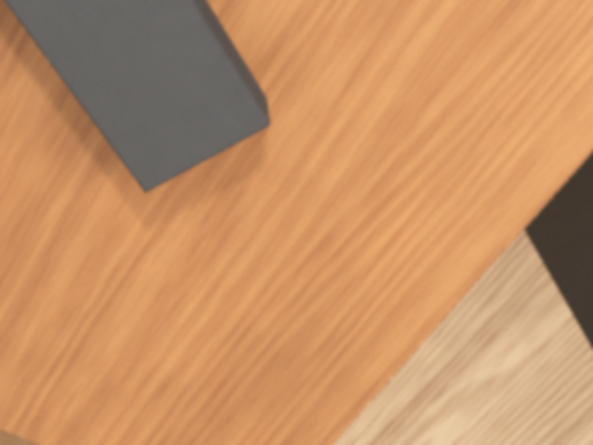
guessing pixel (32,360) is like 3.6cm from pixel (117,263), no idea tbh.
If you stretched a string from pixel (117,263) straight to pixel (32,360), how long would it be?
4.9cm
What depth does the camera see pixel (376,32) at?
25.4cm
